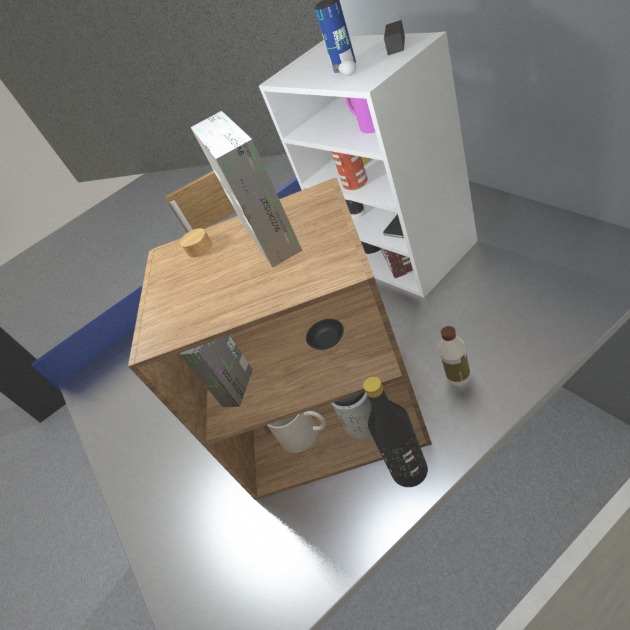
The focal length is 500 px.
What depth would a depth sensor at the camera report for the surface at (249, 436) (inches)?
The depth is 46.5 inches.
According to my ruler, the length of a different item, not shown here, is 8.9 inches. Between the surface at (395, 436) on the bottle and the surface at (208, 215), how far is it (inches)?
It's about 75.6 inches.
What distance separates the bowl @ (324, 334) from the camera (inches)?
Maybe 40.3 inches.
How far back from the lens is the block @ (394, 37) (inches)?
Somewhere near 41.3 inches.
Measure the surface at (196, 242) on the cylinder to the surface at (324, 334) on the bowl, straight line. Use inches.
About 12.2 inches apart.
